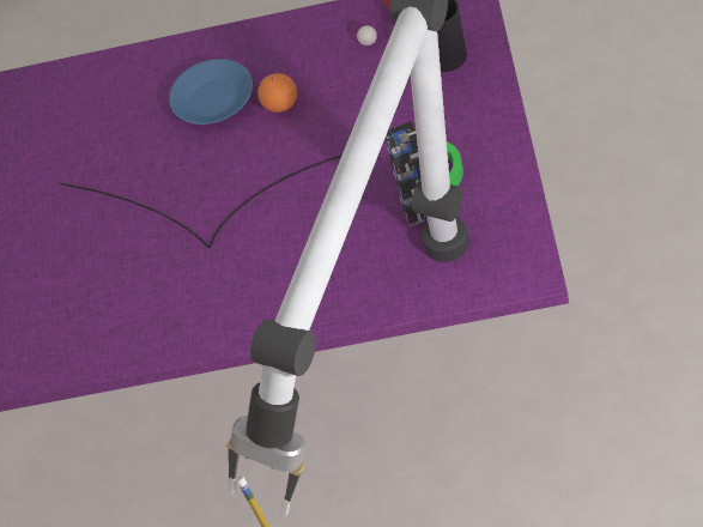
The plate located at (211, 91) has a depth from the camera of 8 ft.
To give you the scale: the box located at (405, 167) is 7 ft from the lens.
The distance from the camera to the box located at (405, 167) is 7 ft.
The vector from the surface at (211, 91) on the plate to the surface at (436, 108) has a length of 2 ft.
